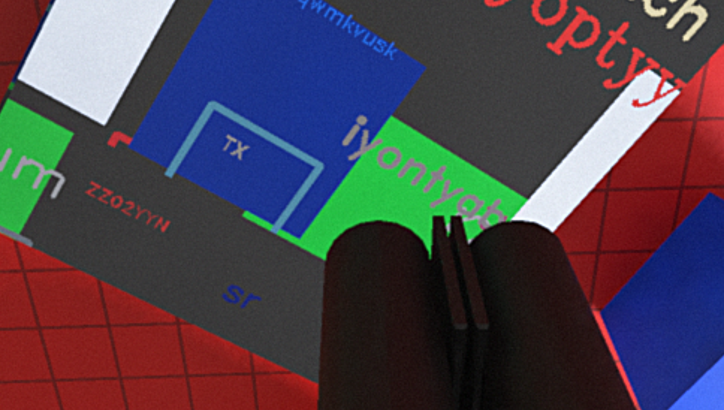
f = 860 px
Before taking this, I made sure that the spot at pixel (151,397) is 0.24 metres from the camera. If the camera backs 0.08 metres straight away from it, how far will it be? 0.32 metres
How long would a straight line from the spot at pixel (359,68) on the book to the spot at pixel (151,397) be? 0.126 metres
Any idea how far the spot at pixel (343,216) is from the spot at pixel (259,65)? 0.036 metres
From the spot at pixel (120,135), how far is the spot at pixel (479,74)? 0.07 metres
